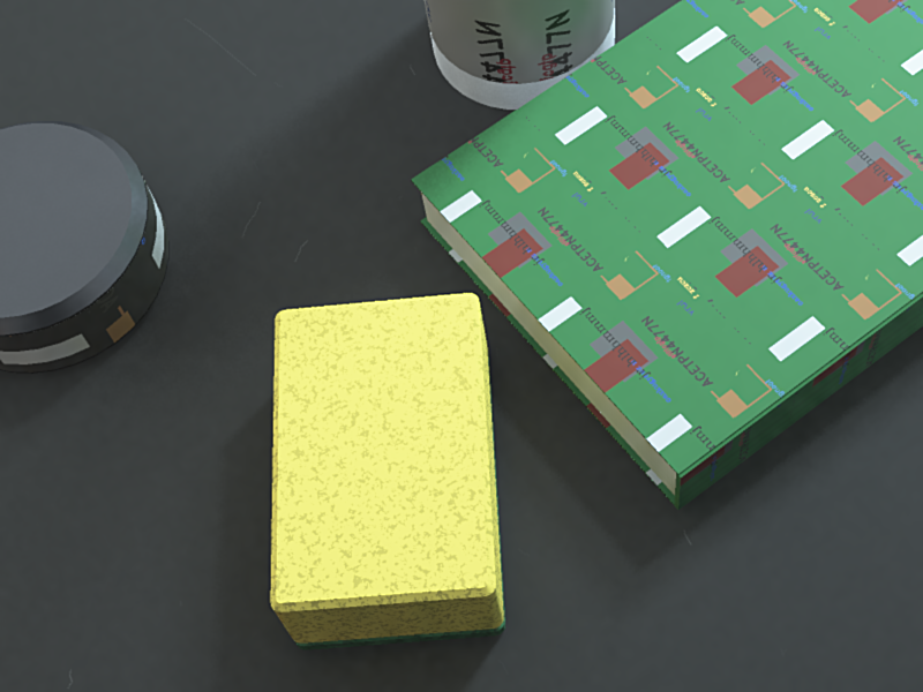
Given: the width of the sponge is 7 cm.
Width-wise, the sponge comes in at 7 cm.
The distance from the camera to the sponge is 47 cm.
